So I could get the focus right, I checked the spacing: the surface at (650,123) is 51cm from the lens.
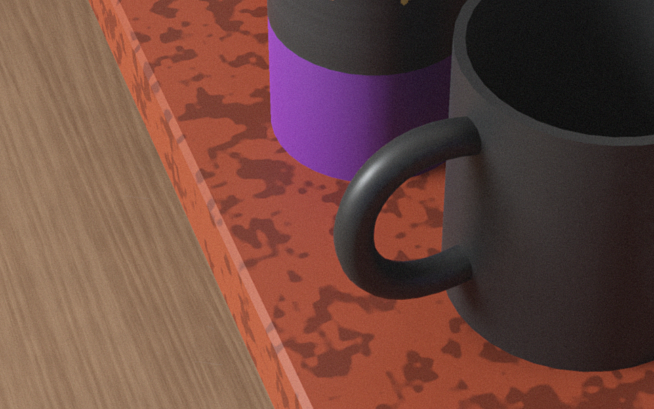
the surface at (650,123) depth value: 51cm
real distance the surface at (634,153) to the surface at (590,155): 1cm
